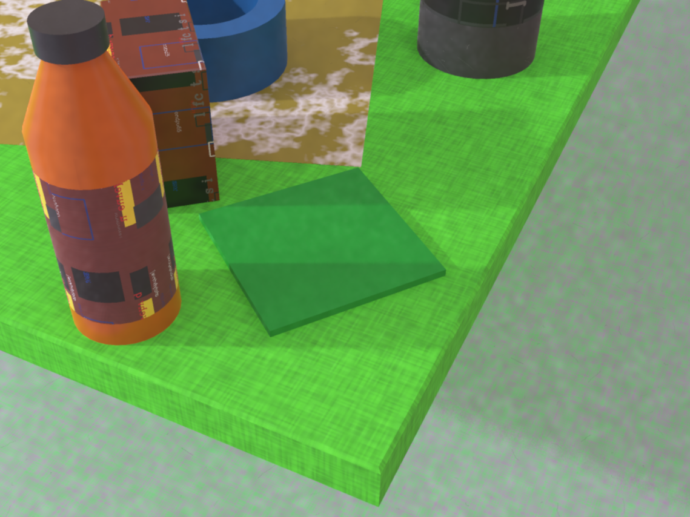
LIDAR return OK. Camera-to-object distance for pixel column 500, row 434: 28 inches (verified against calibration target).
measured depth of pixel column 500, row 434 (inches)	28
